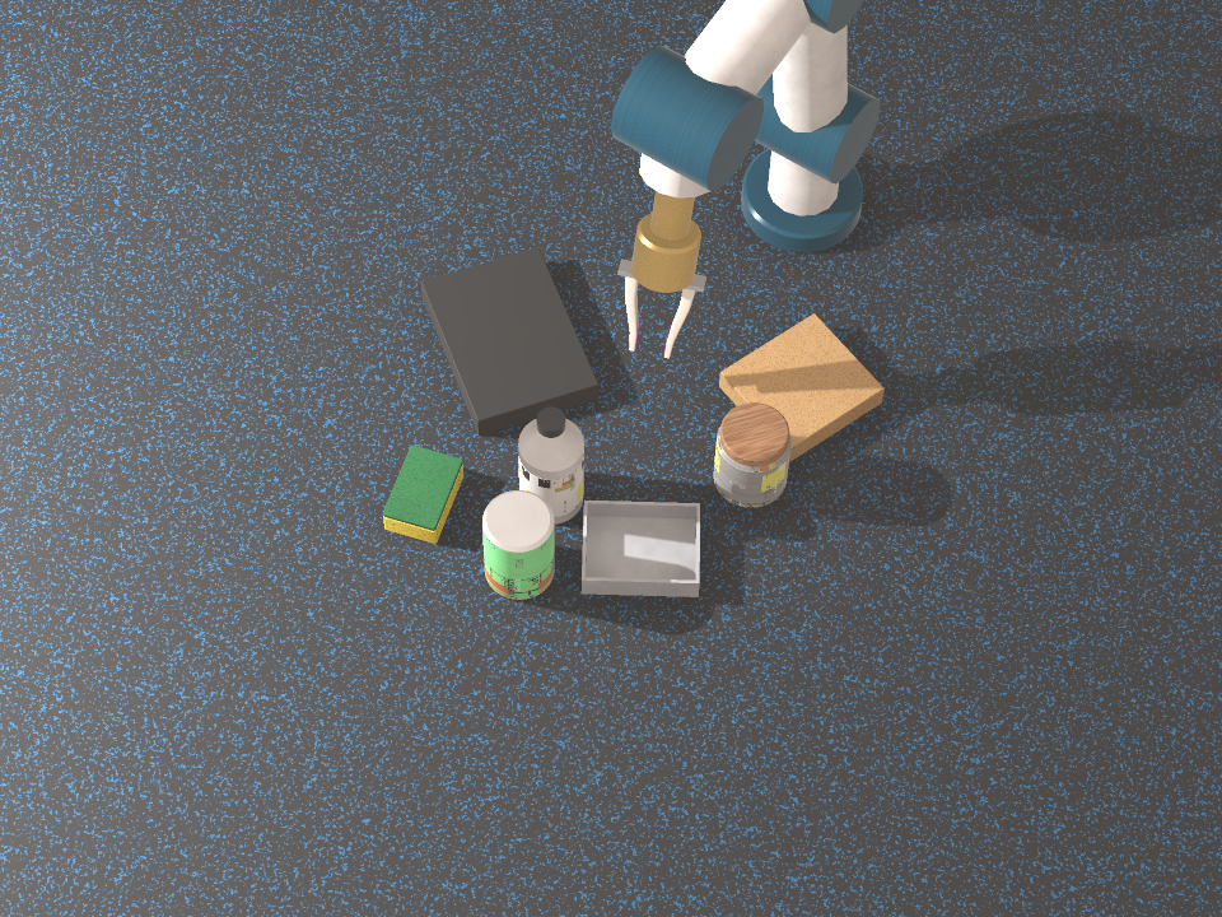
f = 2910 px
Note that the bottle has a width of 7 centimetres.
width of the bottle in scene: 7 centimetres
